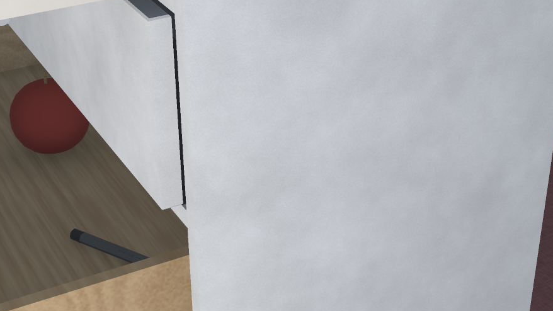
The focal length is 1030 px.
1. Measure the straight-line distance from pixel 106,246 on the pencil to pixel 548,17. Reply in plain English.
About 32.9 centimetres apart.
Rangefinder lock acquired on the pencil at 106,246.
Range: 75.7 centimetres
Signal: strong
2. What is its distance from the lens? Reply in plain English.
75.7 centimetres.
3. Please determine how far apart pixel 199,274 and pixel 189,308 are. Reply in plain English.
I get 4.3 centimetres.
